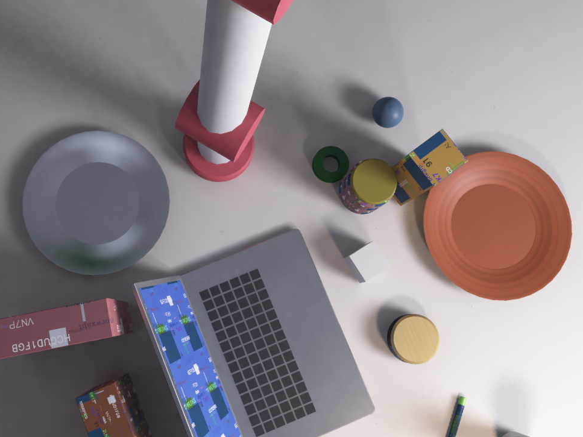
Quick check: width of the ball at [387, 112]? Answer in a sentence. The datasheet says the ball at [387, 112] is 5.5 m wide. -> It looks closer to 5.5 cm, so I'd double-check that 5.5 m.
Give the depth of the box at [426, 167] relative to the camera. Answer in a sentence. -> That's 113.3 cm.
